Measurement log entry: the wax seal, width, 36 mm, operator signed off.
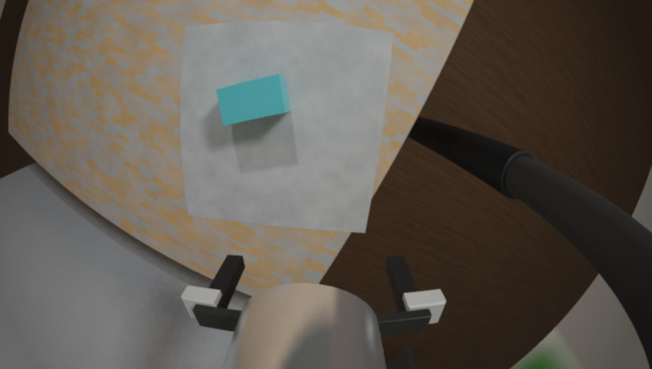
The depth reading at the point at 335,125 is 335 mm.
